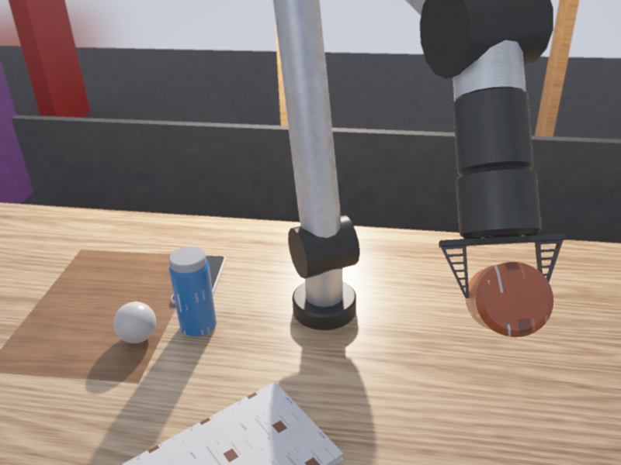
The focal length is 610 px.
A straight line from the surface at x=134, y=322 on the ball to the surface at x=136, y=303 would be 4cm long.
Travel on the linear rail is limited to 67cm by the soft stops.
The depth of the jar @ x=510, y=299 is 51cm.
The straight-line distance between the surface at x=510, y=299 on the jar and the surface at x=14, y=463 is 68cm.
